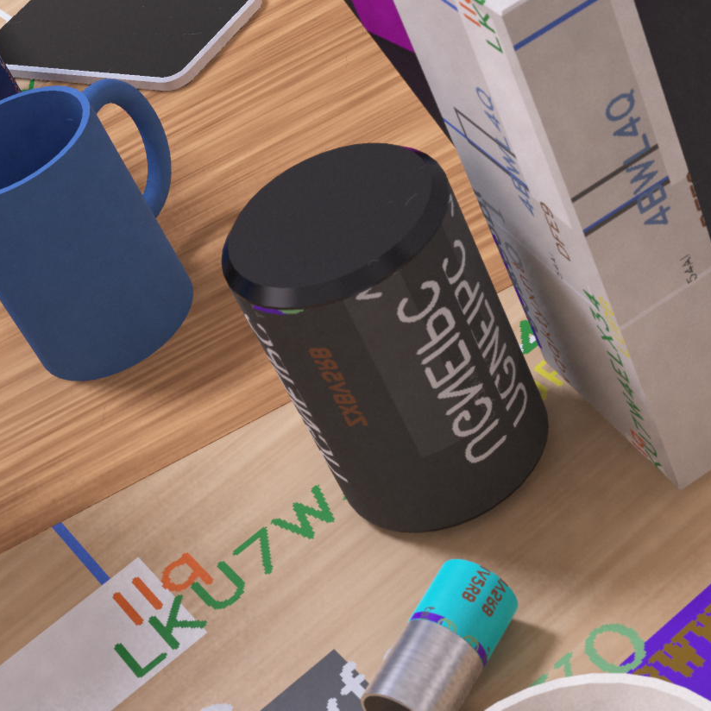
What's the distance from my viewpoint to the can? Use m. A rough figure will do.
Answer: 0.52 m
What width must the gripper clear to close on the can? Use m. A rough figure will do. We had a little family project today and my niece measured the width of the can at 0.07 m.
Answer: 0.07 m
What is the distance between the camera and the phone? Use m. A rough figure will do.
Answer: 0.87 m
